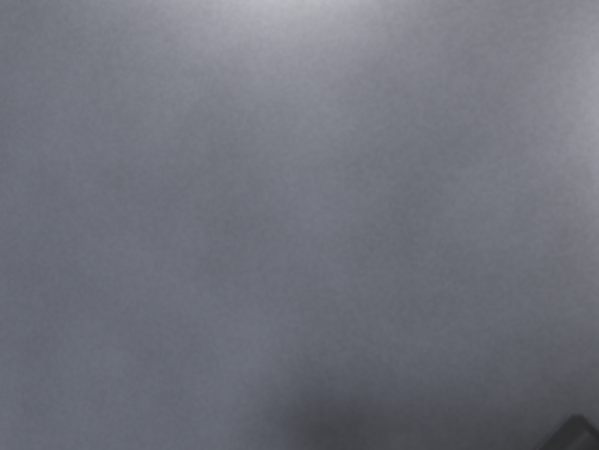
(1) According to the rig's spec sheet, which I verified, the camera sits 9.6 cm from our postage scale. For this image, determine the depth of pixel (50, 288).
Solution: 21.6 cm
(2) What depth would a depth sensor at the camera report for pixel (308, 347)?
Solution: 20.4 cm
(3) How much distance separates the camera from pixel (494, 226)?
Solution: 19.8 cm
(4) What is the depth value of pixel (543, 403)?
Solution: 19.5 cm
